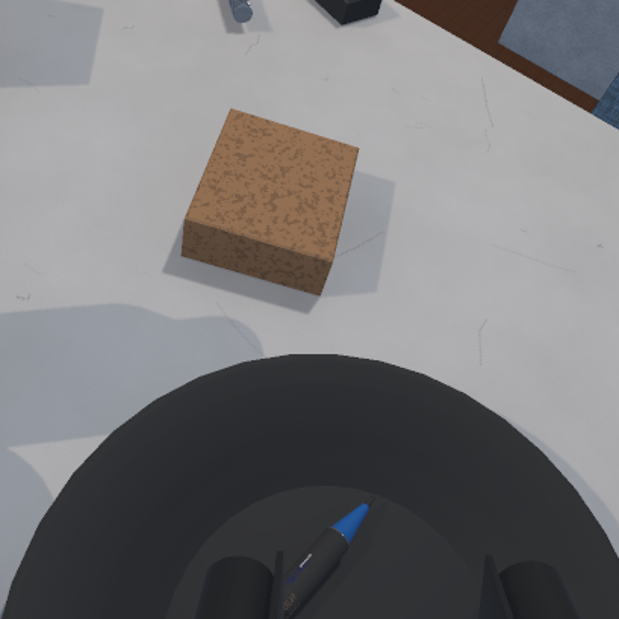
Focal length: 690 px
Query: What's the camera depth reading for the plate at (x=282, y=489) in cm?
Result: 21.4 centimeters
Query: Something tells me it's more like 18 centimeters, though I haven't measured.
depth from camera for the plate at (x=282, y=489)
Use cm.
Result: 21.4 centimeters
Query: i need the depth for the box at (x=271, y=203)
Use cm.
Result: 25.8 centimeters
